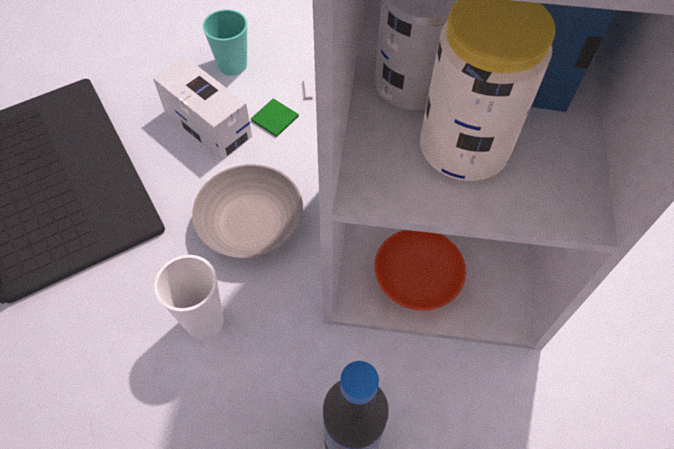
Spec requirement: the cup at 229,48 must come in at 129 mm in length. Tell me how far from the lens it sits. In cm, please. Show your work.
True size ≈ 9.4 cm
Edges: (219, 10), (243, 71)
Size in the image = √((243 − 219)² + (71 − 10)²) = 66 px
Focal length ≈ 610 px
Distance = focal length × true size ÷ size in the image = 610 × 9.4 ÷ 66 = 86.9 cm
